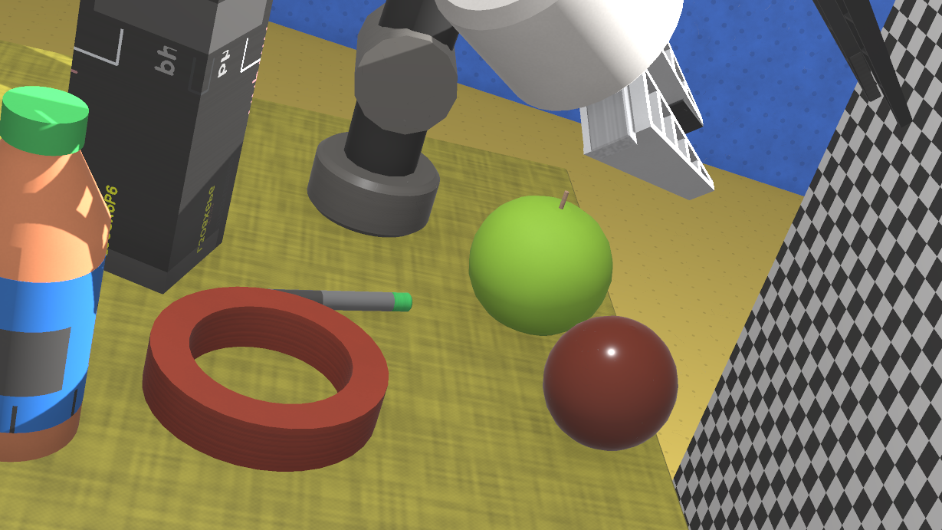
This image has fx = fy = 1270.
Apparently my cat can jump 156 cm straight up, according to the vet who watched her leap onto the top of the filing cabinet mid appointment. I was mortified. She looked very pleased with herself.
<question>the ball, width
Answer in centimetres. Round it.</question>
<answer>about 6 cm</answer>
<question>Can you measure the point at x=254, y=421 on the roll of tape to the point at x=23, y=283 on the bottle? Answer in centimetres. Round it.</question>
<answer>about 12 cm</answer>
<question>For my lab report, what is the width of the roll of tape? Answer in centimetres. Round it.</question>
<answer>about 11 cm</answer>
